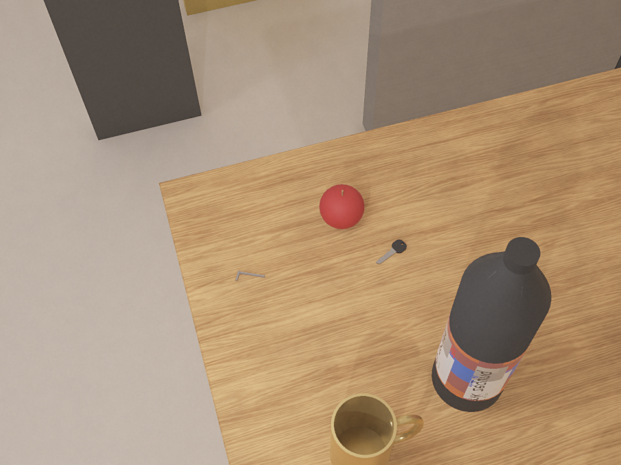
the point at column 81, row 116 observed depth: 239.6cm
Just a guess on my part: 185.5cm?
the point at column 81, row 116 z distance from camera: 239.6cm
